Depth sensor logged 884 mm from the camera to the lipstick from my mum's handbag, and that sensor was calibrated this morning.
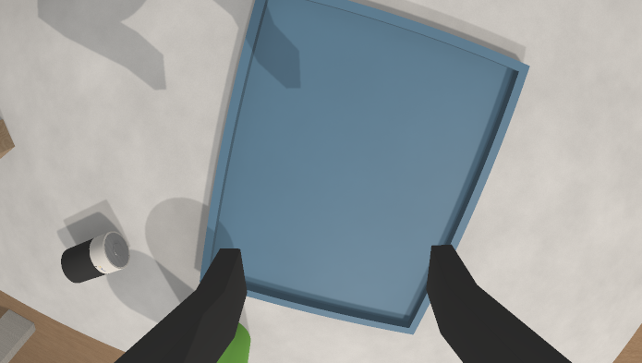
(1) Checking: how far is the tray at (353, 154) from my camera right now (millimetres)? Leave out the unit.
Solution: 270
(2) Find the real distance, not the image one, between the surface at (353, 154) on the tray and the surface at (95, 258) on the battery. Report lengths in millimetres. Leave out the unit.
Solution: 223
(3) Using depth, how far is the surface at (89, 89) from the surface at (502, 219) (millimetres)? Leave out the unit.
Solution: 341
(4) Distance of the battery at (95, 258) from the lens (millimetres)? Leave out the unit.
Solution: 283
